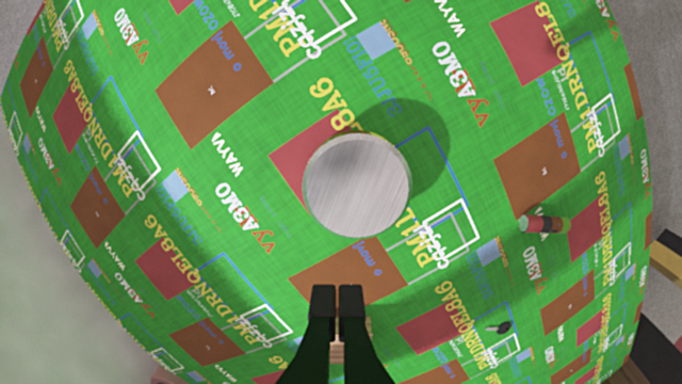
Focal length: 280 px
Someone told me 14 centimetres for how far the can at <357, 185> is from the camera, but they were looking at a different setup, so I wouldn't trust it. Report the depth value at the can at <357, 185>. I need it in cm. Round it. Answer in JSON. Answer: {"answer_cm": 21}
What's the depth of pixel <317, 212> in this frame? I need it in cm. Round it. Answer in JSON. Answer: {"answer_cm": 22}
